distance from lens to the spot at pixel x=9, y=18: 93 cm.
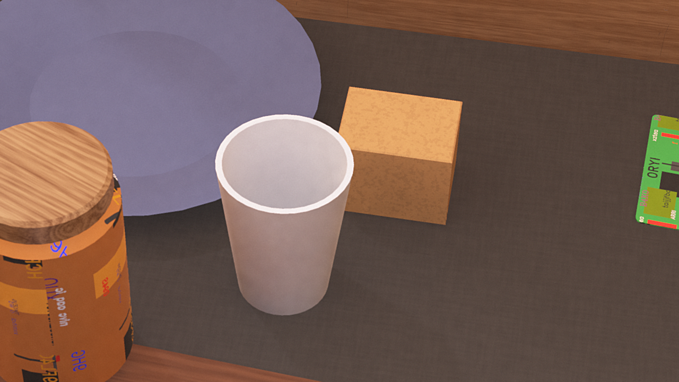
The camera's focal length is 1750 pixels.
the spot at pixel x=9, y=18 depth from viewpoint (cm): 93
